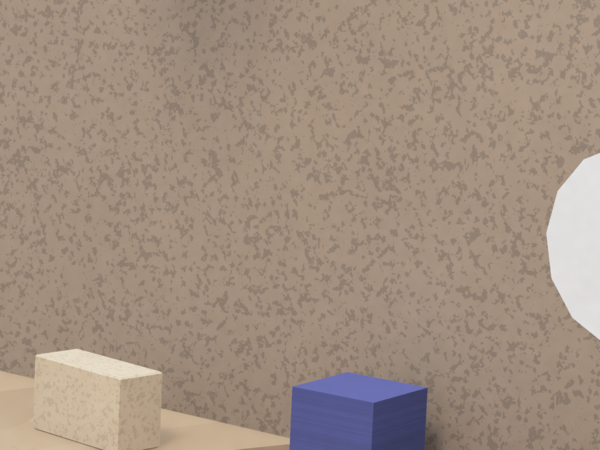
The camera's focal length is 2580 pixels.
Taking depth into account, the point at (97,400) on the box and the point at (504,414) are 7.3 inches apart.
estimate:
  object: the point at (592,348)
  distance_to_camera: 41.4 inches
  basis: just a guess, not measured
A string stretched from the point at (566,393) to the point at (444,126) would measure 5.1 inches.
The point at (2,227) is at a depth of 52.1 inches.
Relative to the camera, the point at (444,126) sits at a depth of 45.1 inches.
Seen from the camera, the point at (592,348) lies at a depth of 43.7 inches.
